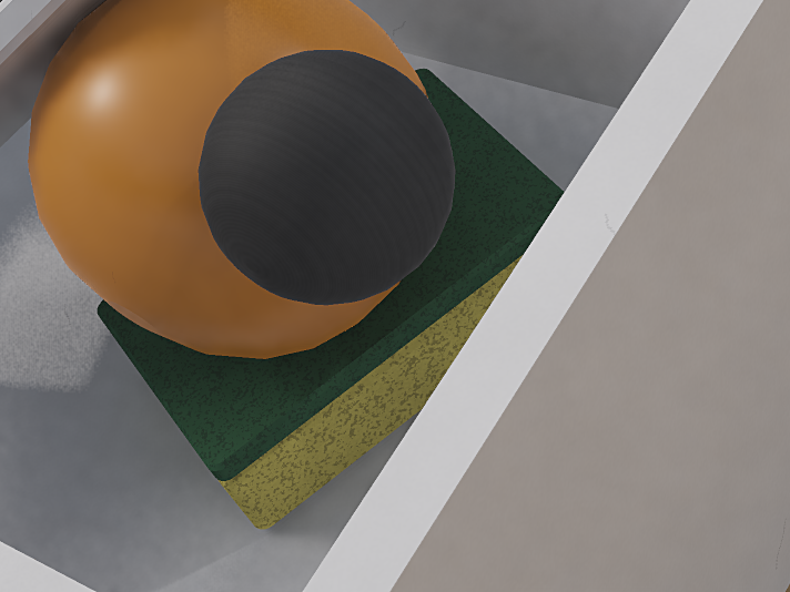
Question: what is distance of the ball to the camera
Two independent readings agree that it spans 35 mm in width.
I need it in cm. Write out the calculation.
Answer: Physical span ≈ 3.5 cm, as given
Edge pixels: (199, 177), (454, 177)
Span in pixels = 454 - 199 = 255 px
Focal length ≈ 1840 px
Distance = focal length · physical span / span in pixels = 1840 · 3.5 / 255 = 25.3 cm
